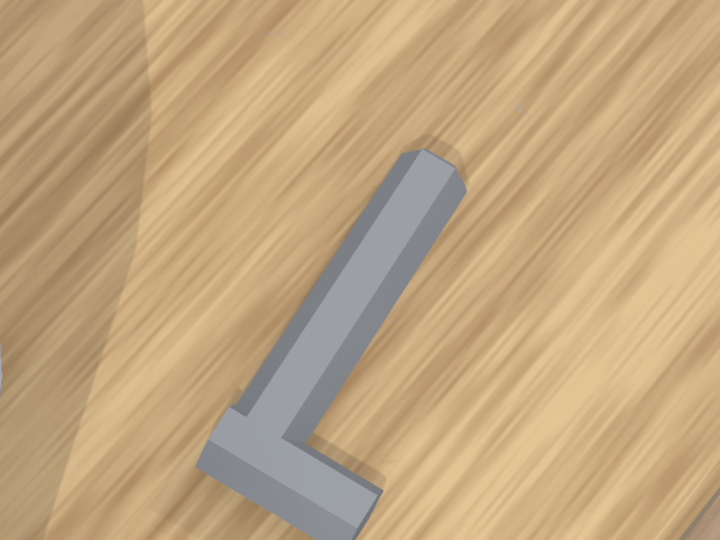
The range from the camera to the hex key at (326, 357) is 34.9 centimetres.
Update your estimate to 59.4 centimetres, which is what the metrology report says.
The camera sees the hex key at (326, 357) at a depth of 59.4 centimetres.
